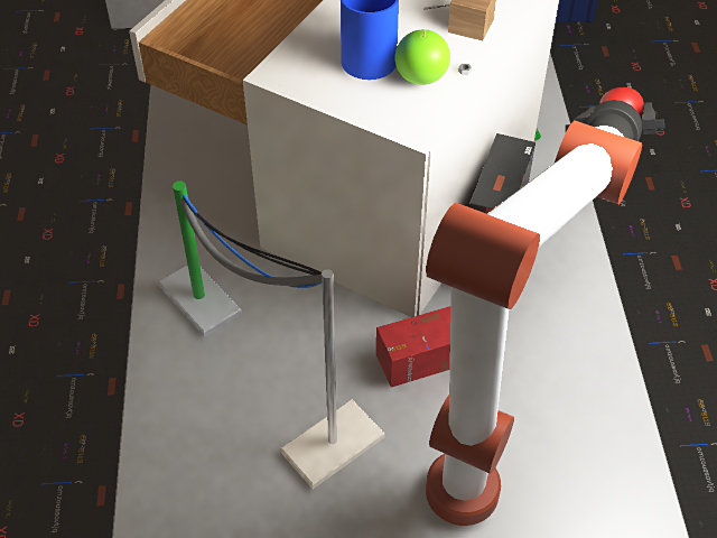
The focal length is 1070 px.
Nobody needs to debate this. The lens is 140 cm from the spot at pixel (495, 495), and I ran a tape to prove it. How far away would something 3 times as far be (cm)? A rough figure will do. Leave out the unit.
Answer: 420
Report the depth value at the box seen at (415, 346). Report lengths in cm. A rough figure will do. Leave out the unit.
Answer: 151
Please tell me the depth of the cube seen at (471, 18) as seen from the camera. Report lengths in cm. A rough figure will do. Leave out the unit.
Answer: 148
